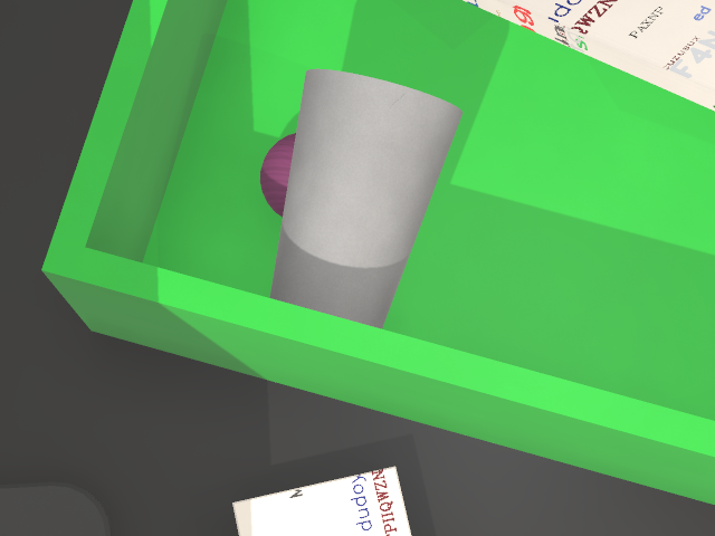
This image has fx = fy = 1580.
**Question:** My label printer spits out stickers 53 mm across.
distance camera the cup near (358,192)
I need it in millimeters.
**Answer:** 658

